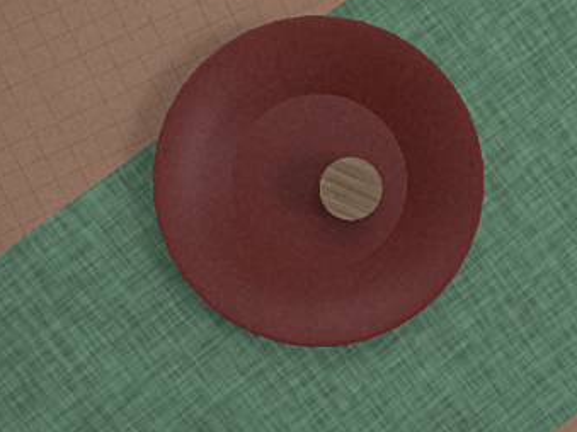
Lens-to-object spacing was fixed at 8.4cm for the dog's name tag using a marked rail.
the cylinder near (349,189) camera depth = 28.8cm
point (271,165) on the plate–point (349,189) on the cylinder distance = 4.3cm
